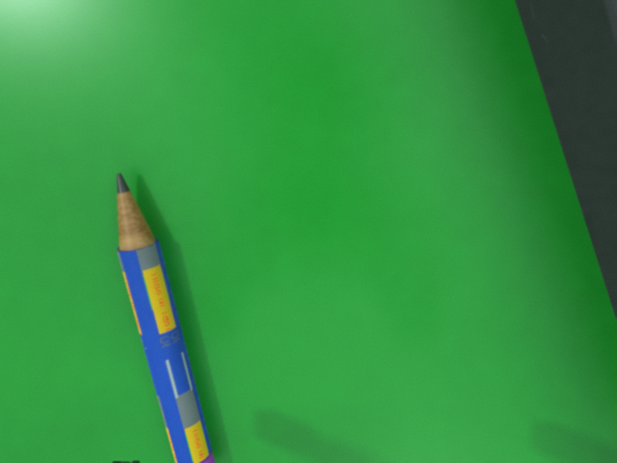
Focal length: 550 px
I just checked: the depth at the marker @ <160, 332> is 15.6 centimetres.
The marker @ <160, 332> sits 15.6 centimetres from the camera.
